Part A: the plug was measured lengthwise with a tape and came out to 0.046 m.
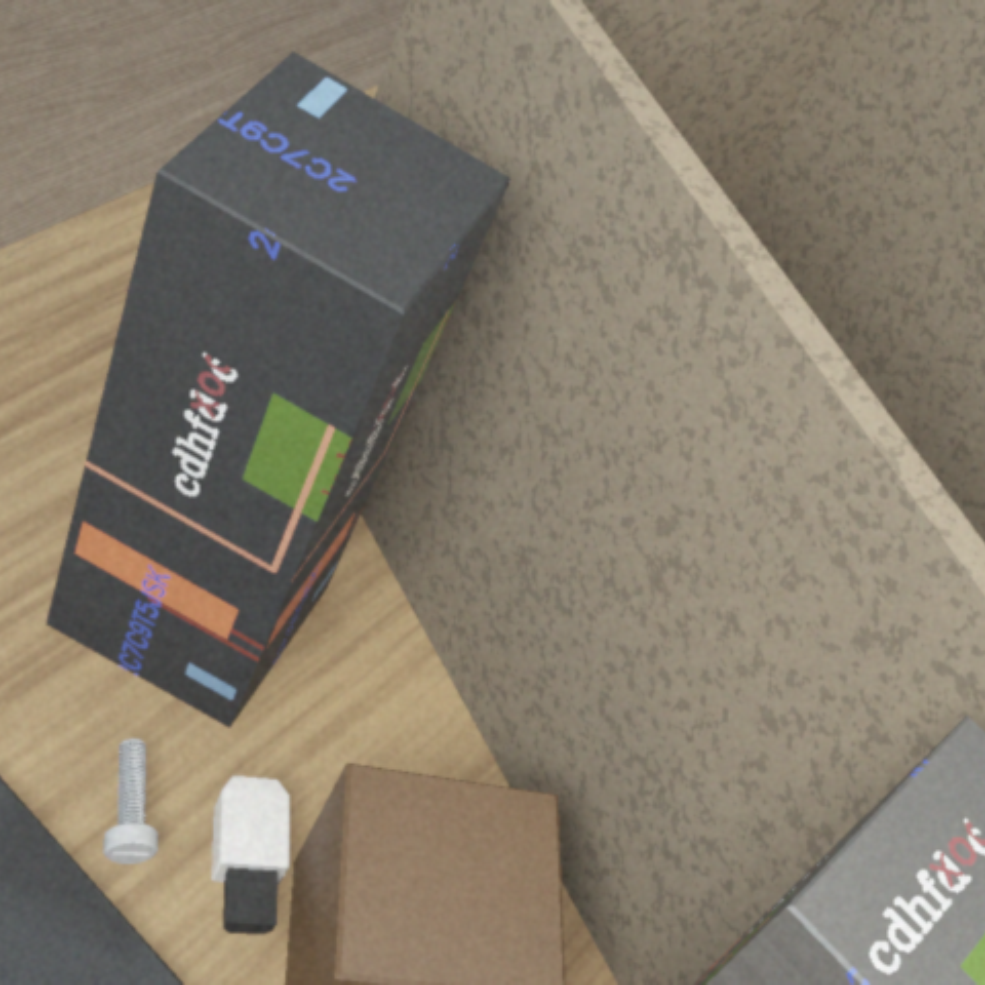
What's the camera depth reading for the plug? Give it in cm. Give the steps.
True span ≈ 4.6 cm (as stated)
Edge pixels: (250, 778), (250, 932)
Span in the image = 932 − 778 = 154 px
Focal length ≈ 1620 px
Depth = focal length × true span ÷ span in the image = 1620 × 4.6 ÷ 154 = 48.4 cm
